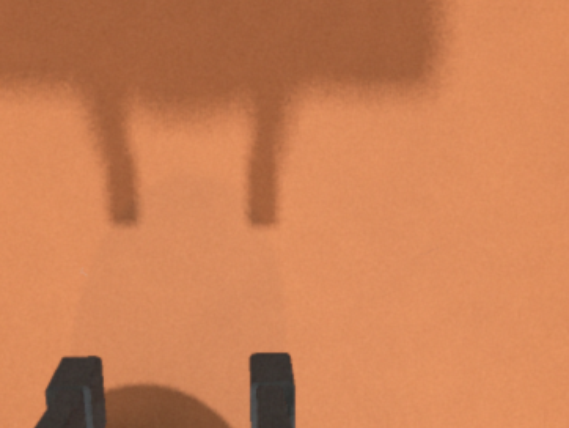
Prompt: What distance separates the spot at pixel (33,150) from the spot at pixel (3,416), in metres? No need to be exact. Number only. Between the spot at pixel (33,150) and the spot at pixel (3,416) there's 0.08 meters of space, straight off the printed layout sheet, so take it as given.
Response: 0.08

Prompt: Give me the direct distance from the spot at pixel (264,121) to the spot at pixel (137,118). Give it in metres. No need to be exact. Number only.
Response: 0.03

